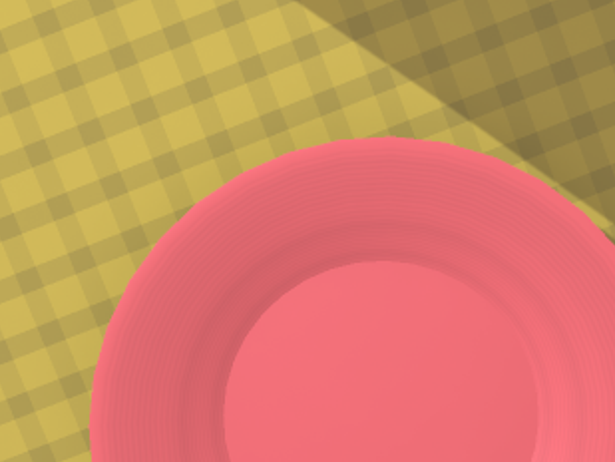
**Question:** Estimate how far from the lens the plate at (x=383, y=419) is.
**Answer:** ~9.3 inches

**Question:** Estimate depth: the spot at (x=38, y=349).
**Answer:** ~9.5 inches

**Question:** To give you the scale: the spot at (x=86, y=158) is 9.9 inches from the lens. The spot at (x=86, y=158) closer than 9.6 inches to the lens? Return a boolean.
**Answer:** false

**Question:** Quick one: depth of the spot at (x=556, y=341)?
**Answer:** ~9.6 inches

